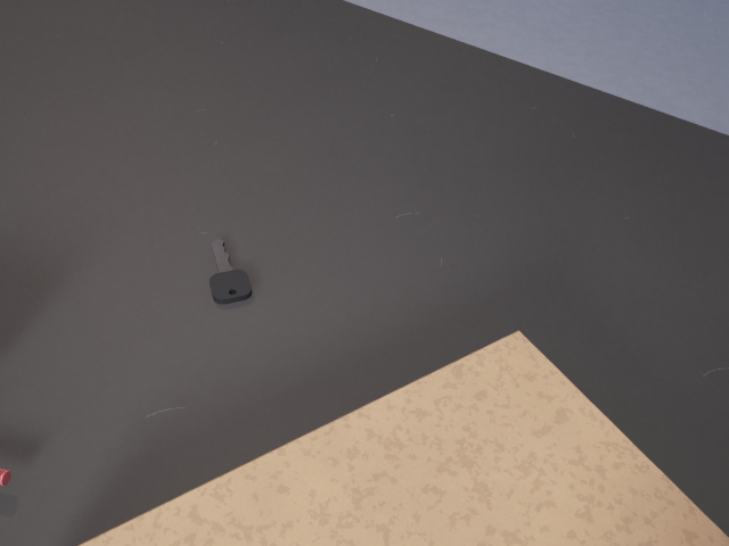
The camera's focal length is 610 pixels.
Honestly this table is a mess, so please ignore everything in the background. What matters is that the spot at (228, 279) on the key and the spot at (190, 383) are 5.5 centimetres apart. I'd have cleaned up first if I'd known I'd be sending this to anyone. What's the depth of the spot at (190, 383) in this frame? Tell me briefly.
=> 23.4 centimetres.
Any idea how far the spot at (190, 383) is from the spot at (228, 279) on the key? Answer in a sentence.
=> It comes to 5.5 centimetres.
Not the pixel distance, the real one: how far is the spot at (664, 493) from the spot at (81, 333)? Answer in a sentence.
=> I get 21.8 centimetres.
